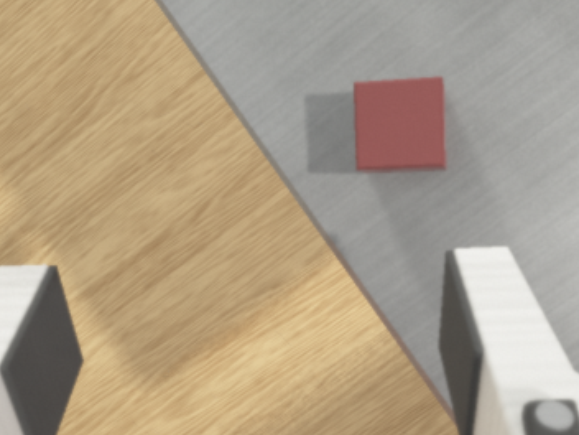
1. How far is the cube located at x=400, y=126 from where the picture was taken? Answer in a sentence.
I'd say 15.7 centimetres.
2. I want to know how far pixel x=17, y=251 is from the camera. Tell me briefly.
Approximately 93.5 centimetres.
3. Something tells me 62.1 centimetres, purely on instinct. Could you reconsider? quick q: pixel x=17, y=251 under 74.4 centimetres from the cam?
No.
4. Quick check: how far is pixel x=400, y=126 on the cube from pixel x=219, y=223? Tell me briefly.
Somewhere around 72.2 centimetres.
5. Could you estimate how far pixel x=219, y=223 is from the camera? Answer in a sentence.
The depth is 87.1 centimetres.
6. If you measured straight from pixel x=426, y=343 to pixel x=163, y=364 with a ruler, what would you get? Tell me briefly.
Around 75.5 centimetres, point to point.
